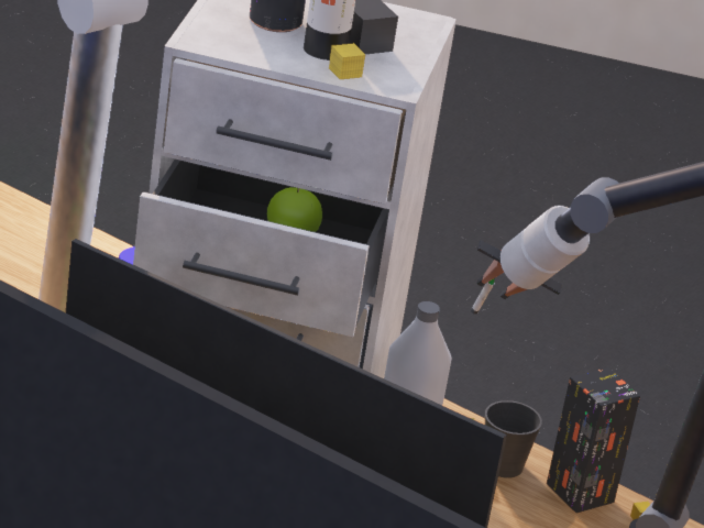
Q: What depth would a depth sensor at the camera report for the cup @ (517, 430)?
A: 3.52 m.
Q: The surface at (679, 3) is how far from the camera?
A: 6.16 m.
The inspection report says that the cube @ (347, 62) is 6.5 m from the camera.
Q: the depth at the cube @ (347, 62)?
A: 6.5 m.
